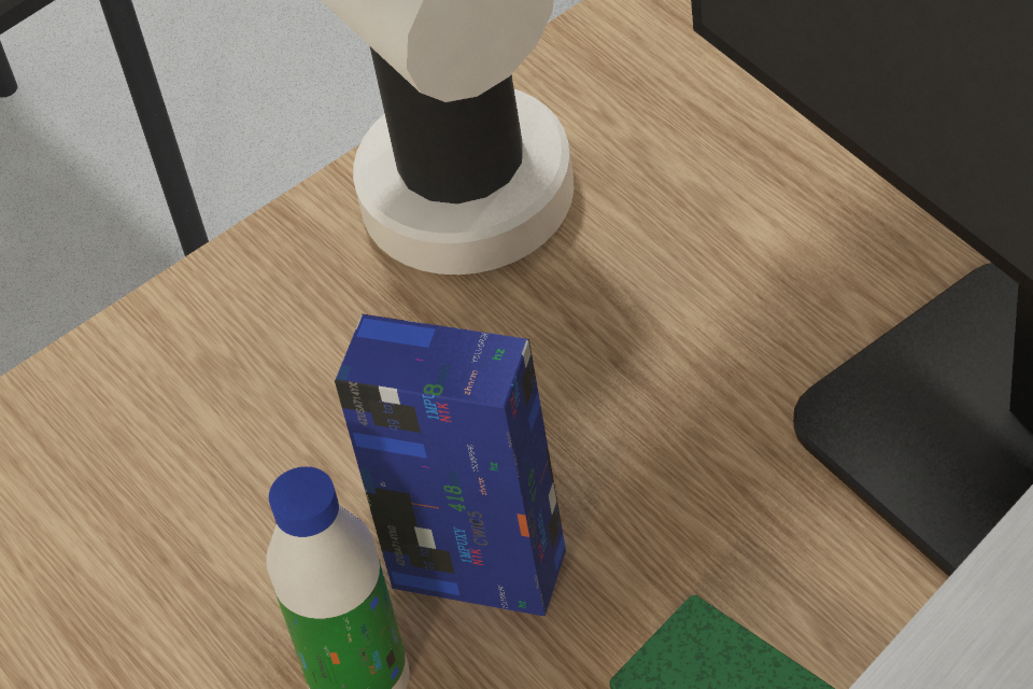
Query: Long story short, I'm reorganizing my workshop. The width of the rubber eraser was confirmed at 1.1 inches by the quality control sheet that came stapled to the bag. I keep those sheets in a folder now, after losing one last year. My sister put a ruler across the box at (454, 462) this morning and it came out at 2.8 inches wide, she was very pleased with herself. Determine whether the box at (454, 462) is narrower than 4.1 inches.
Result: yes
